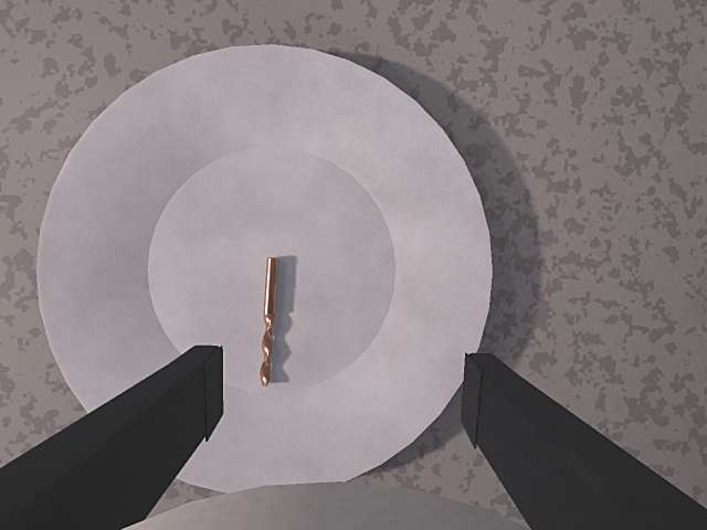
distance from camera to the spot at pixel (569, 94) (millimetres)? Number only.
269
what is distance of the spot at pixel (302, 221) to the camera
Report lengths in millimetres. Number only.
257
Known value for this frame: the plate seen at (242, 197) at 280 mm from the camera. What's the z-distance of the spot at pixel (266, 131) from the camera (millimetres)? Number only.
278
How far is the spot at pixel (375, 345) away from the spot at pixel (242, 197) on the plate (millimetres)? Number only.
126
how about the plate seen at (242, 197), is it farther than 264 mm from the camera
yes
